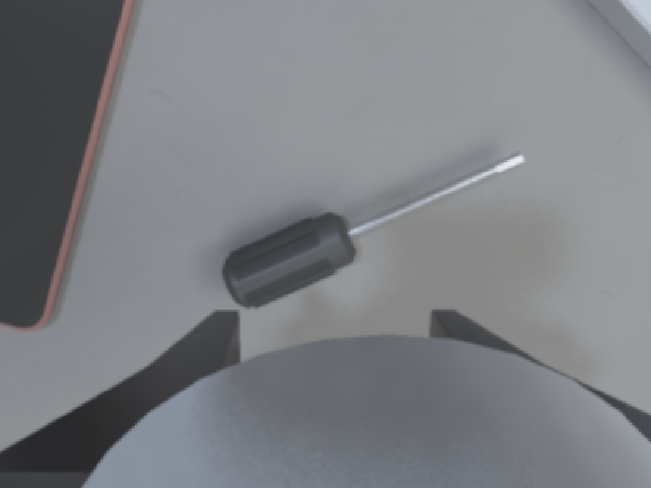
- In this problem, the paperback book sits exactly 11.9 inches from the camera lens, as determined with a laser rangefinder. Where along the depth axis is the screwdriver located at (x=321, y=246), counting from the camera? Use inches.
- Around 8.8 inches
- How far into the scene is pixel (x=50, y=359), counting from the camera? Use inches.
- Around 9.8 inches
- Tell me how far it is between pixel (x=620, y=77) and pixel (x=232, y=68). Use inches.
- Around 5.5 inches
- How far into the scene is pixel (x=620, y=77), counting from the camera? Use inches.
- Around 9.3 inches
